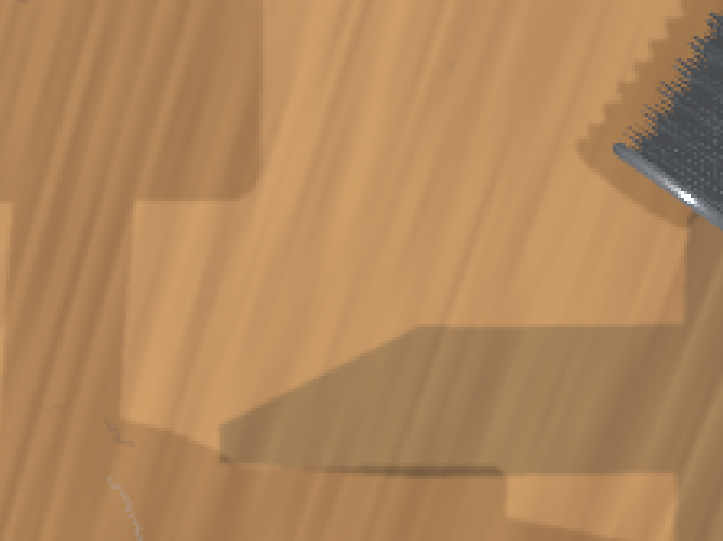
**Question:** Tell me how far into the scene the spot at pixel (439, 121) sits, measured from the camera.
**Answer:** Estimated at 22.3 centimetres.

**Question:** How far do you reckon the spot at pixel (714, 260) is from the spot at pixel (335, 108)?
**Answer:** I get 5.5 centimetres.

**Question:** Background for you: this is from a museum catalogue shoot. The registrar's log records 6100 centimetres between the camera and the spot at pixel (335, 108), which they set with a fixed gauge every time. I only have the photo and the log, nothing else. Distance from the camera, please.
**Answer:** About 22.1 centimetres, going by the photo. Is 6100 centimetres a typo?

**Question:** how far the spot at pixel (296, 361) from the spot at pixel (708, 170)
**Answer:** It's about 6.1 centimetres.

